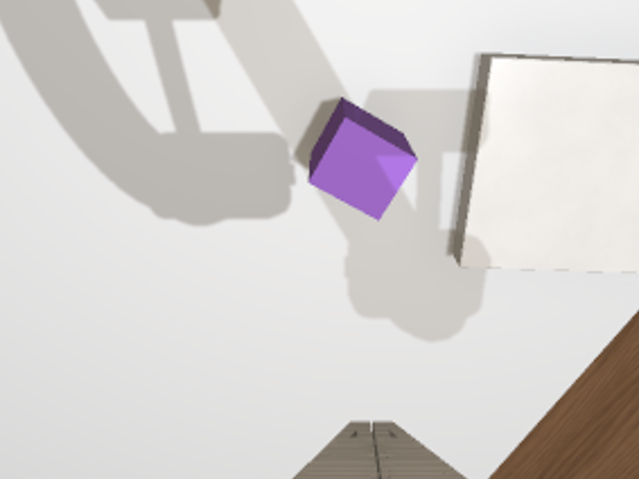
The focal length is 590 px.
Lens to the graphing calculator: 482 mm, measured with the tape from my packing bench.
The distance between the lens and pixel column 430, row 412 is 528 mm.
